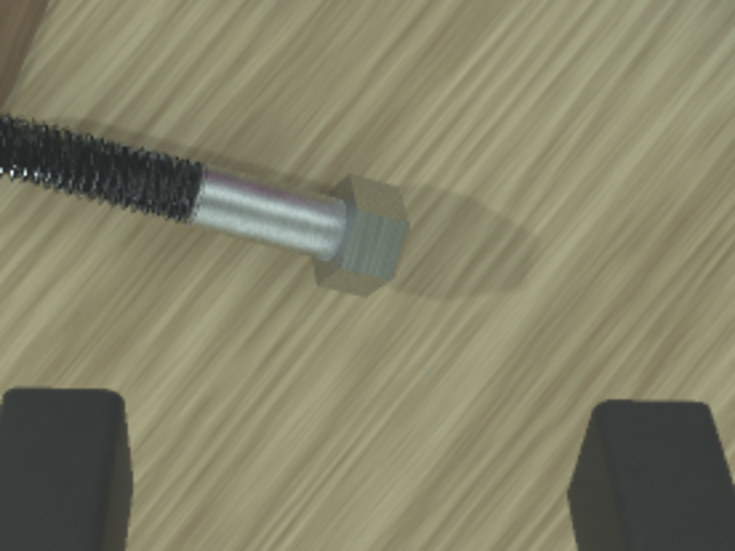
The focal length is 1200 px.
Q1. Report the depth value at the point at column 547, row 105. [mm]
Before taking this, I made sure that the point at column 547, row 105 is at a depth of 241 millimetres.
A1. 241 millimetres.

